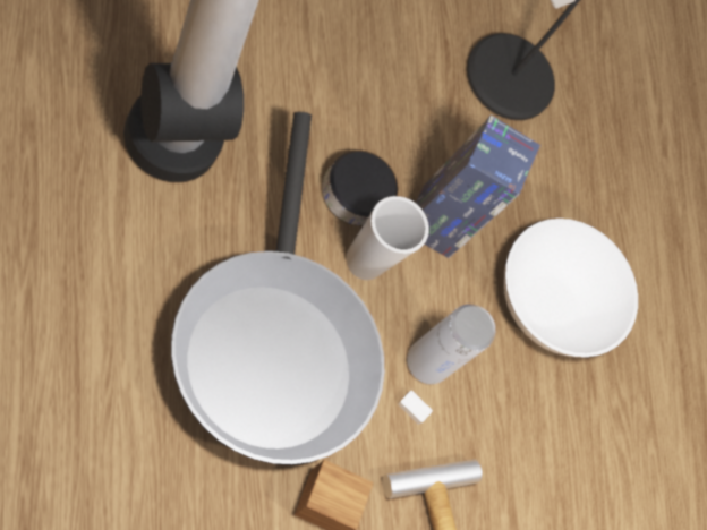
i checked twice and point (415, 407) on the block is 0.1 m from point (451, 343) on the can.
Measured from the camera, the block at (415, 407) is 1.5 m away.
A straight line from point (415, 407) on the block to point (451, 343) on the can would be 0.1 m long.
